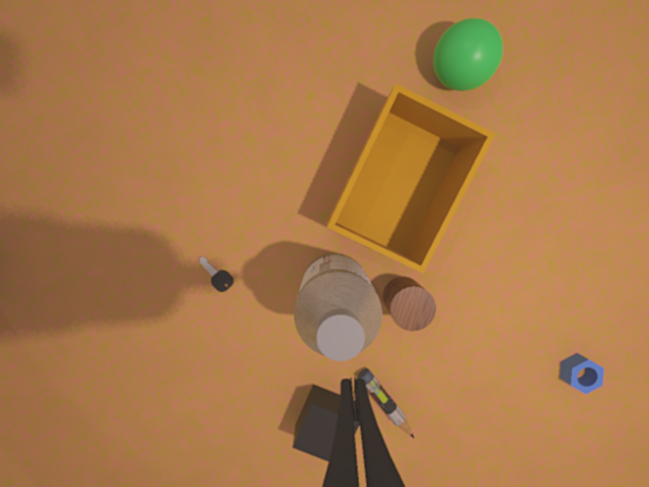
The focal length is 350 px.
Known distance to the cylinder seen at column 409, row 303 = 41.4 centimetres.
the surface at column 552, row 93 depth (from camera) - 44.2 centimetres.
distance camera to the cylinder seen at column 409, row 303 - 41.4 centimetres.
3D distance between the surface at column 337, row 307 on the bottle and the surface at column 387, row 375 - 23.4 centimetres.
